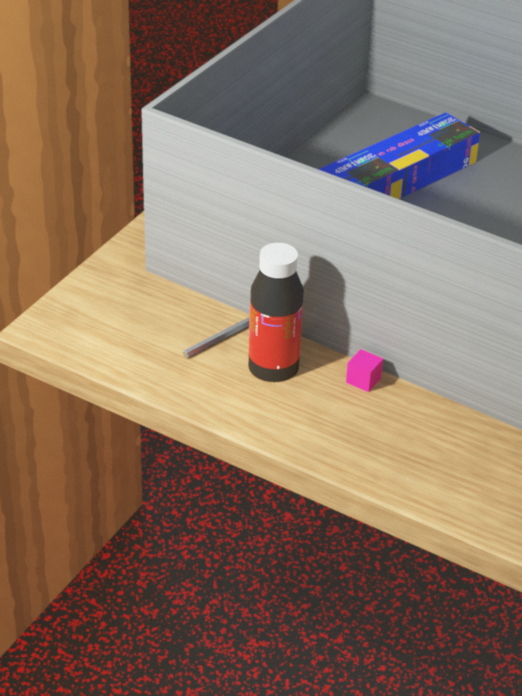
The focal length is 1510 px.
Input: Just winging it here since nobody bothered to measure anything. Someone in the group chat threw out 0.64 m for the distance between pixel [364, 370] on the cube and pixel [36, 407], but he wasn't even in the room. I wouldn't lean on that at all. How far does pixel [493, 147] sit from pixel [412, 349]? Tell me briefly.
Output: 0.39 m
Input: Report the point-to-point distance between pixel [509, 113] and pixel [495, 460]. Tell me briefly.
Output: I get 0.48 m.
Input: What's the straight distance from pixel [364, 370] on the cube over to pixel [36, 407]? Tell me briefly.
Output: I get 0.88 m.
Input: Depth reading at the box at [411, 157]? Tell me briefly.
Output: Depth: 1.47 m.
